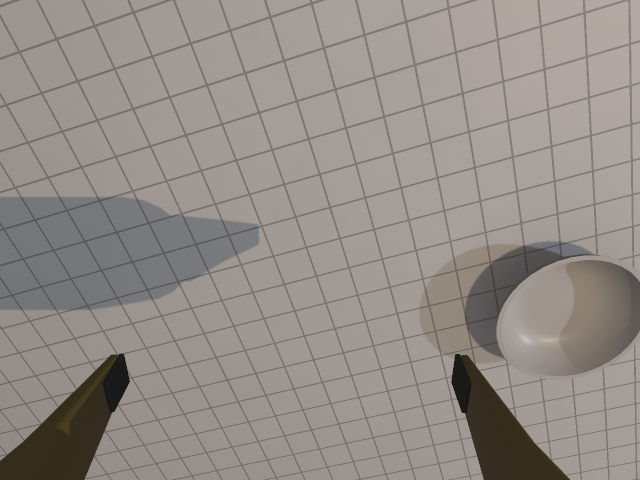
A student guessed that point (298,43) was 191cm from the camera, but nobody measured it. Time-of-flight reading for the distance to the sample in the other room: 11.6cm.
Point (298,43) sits 23.8cm from the camera.
